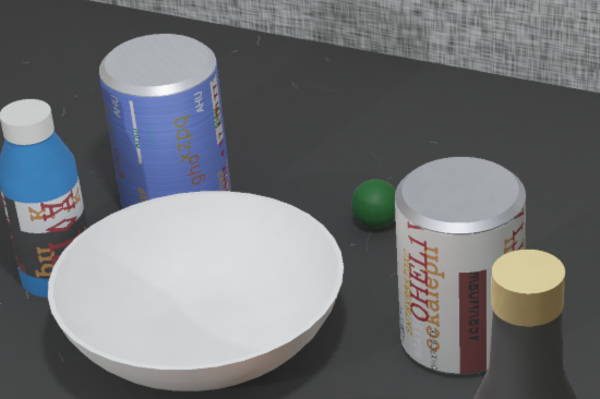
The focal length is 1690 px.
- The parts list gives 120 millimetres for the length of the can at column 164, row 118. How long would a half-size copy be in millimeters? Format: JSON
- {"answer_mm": 60}
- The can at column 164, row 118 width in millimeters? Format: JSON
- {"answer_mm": 84}
